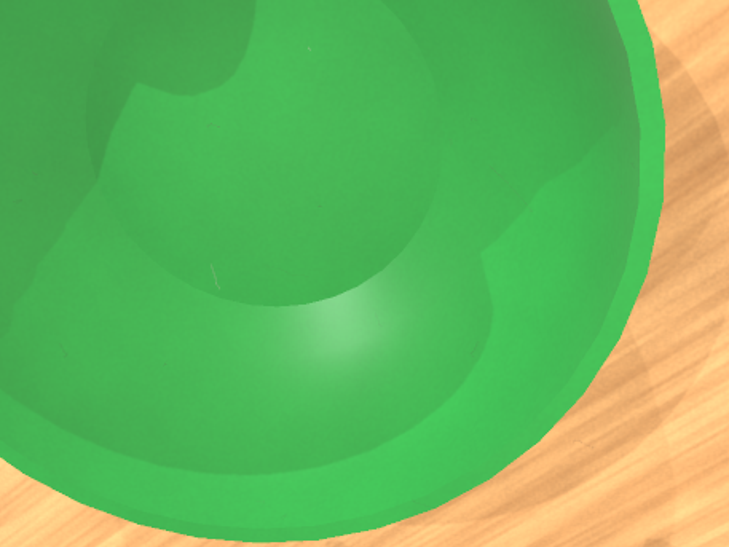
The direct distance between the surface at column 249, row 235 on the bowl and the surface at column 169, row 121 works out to 0.024m.
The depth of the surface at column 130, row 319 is 0.143m.
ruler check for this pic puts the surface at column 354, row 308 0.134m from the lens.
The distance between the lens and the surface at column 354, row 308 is 0.134m.
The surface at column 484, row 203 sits 0.122m from the camera.
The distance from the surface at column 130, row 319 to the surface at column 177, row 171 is 0.027m.
